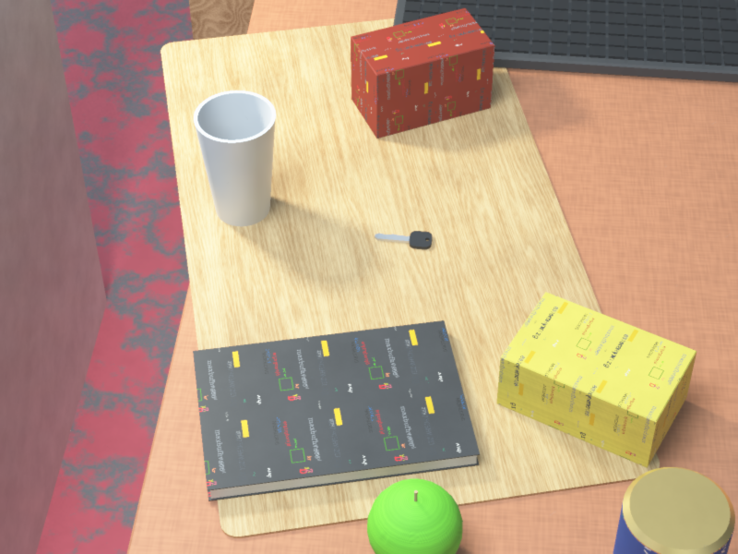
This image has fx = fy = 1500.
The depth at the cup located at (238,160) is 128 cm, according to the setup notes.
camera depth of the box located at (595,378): 114 cm
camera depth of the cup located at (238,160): 128 cm
